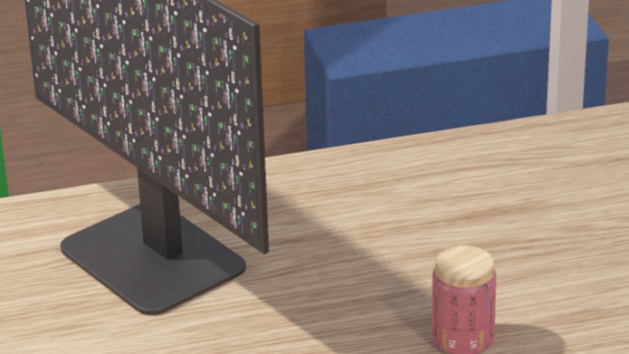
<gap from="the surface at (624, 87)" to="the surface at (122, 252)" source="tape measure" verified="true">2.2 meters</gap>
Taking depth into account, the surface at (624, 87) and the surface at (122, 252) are 2.2 meters apart.
